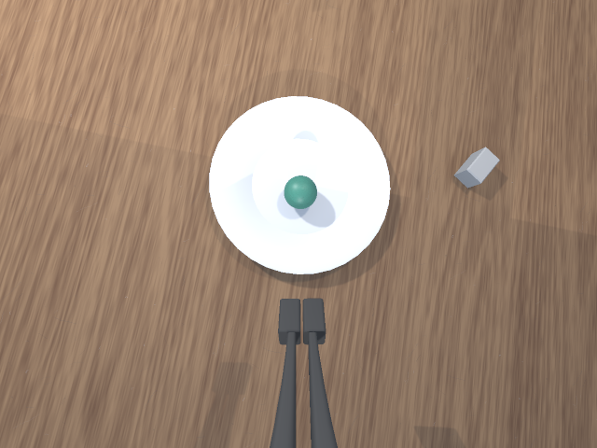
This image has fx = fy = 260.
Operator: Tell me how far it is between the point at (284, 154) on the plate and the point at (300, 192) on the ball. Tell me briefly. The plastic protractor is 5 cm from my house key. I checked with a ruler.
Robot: Looks like 5.8 cm.
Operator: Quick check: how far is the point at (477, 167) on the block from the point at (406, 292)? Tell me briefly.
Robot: roughly 15 cm
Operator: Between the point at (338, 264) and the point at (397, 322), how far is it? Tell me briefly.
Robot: Straight line: 9.1 cm.
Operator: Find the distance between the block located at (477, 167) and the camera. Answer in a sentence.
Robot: I'd say 27.1 cm.
